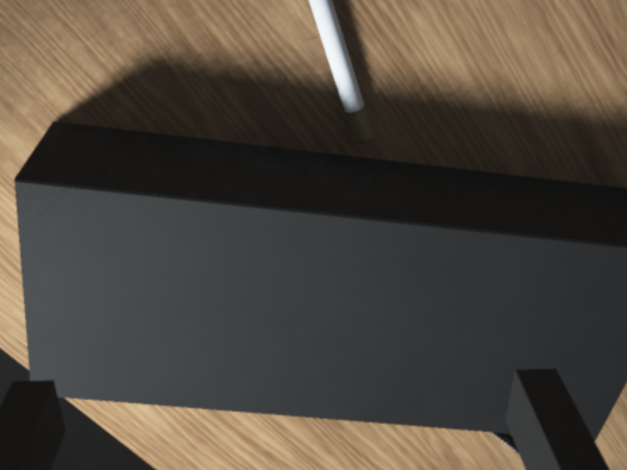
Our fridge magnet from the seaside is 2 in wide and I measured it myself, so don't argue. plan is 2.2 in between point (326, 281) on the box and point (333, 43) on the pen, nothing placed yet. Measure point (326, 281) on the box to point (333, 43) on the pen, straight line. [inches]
Approx. 3.5 in
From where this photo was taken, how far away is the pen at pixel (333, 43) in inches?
Approx. 10.3 in
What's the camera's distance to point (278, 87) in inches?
Approx. 10.9 in
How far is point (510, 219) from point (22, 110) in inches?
Approx. 7.8 in
